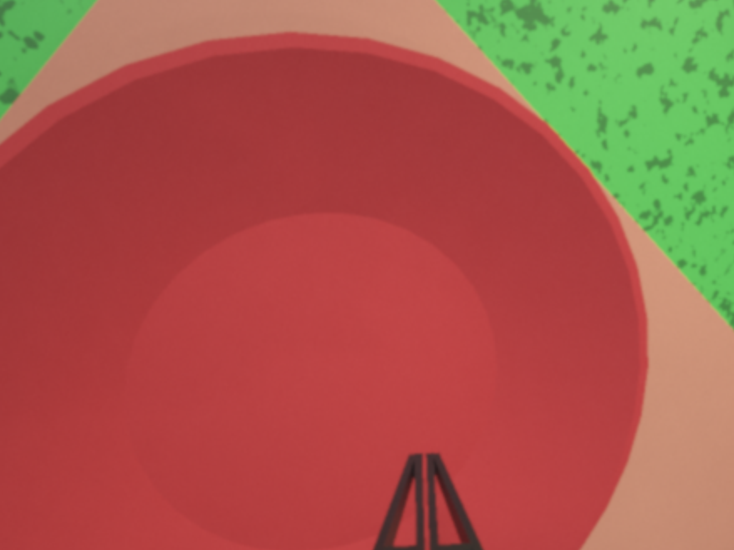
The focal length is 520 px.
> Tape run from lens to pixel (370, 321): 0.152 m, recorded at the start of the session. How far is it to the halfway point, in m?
0.076
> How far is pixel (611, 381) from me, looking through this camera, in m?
0.153
